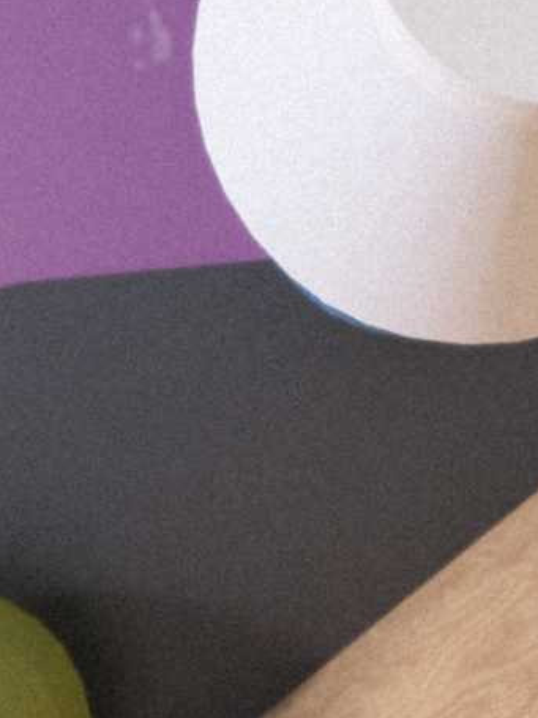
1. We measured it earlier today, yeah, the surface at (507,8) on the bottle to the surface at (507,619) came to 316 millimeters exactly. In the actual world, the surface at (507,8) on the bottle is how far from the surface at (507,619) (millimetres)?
316
